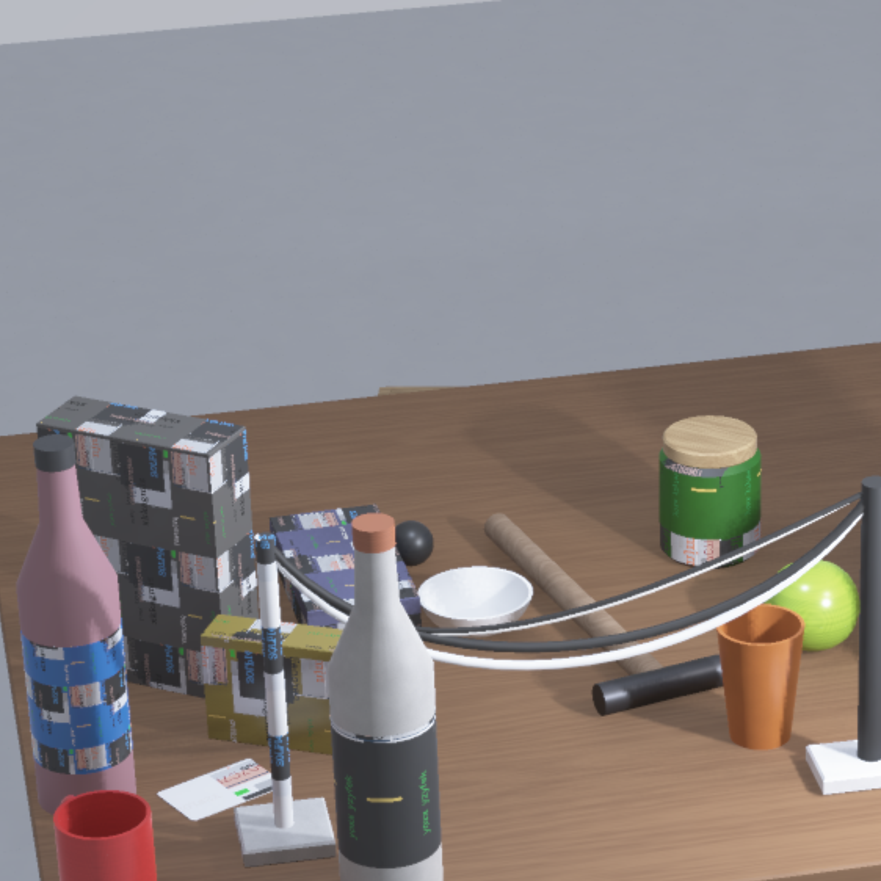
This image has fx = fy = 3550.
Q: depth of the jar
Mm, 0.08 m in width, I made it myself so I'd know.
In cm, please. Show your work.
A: Real size = 8.0 cm, as given
Opposite edges: (660, 491), (759, 491)
Size in pixels = 759 − 660 = 99 px
Depth = focal length × real size ÷ size in pixels = 3550 × 8.0 ÷ 99 = 286.9 cm
